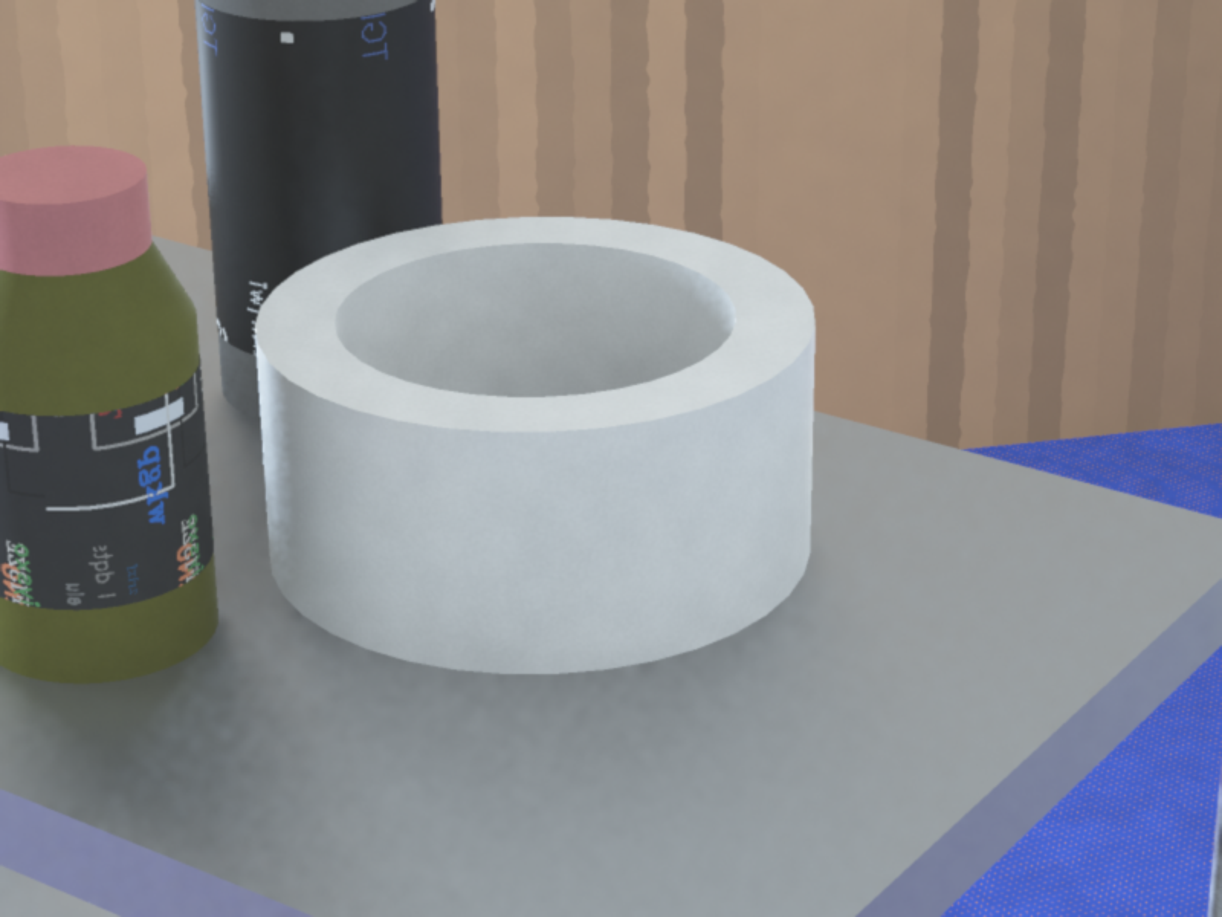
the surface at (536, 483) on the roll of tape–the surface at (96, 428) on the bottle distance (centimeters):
7.7
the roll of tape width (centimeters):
10.2
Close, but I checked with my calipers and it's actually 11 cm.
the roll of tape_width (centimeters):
11
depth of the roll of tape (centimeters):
56.4
